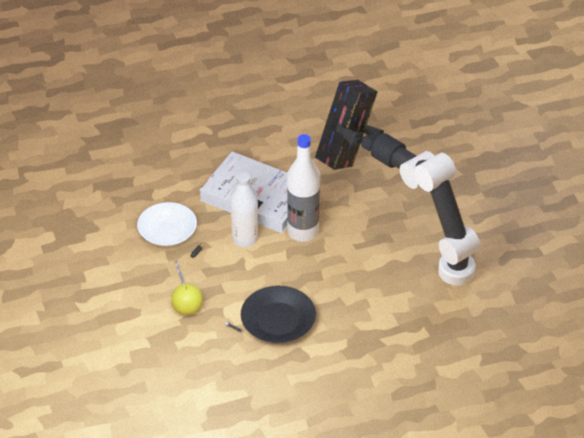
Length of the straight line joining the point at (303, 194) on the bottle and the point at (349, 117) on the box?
0.8 feet
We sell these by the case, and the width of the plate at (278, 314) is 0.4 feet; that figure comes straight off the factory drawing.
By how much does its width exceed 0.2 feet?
0.2 feet
